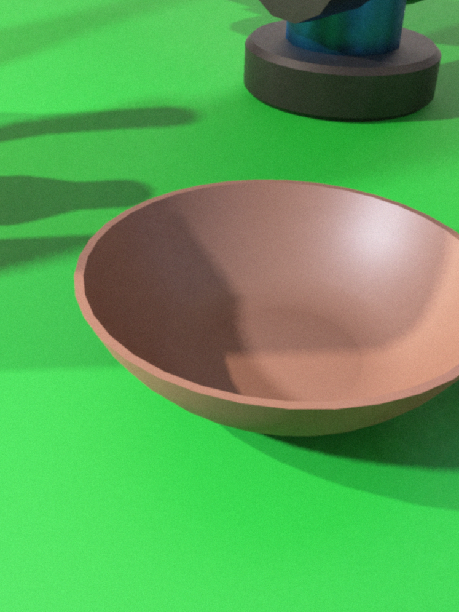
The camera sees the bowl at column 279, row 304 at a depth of 30.5 centimeters.
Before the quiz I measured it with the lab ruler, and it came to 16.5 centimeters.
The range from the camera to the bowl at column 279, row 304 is 16.5 centimeters.
